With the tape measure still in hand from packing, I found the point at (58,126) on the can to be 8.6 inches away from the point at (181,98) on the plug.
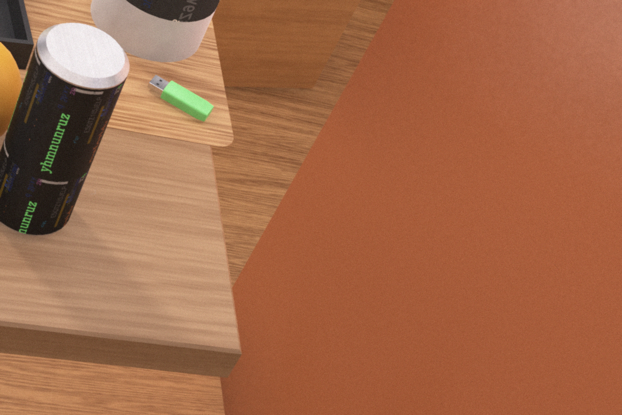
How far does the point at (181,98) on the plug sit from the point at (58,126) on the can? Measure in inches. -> 8.6 inches.
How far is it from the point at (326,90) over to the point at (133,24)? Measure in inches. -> Approx. 60.3 inches.
